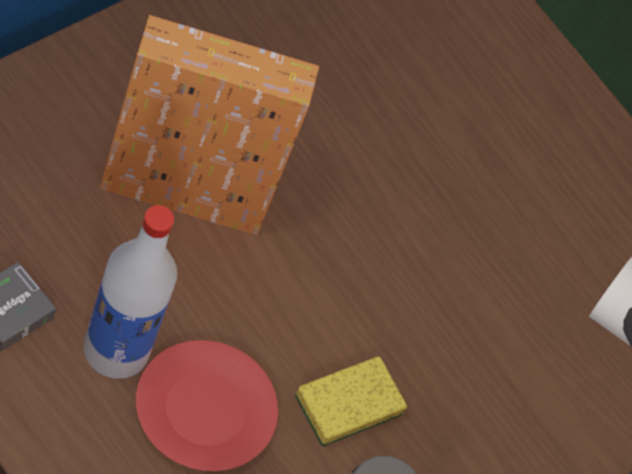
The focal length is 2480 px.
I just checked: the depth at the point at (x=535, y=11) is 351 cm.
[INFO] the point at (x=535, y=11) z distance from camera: 351 cm
